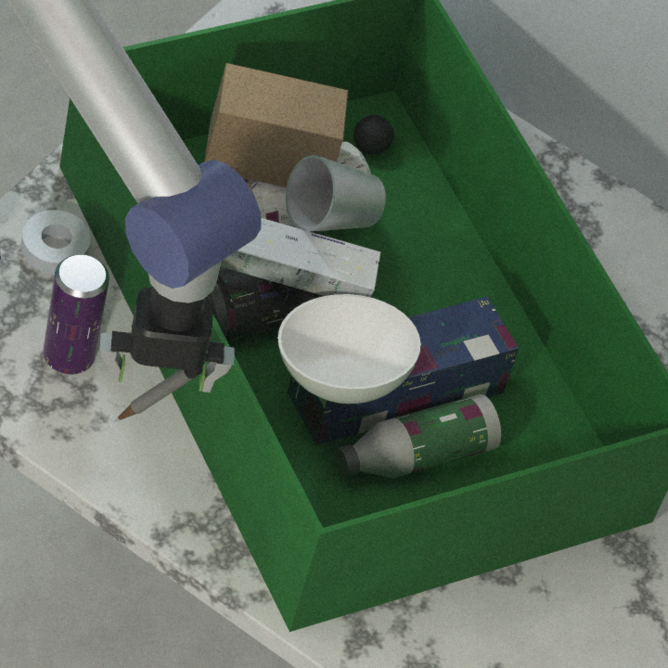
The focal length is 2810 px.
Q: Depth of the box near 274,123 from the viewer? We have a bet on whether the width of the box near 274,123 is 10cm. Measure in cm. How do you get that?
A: Real size ~ 13.3 cm
Edge pixels: (211, 115), (341, 144)
Size in the image = sqrt((341 - 211)**2 + (144 - 115)**2) = 133 px
Distance from the camera = focal length * real size / size in the image = 2810 * 13.3 / 133 = 281.0 cm
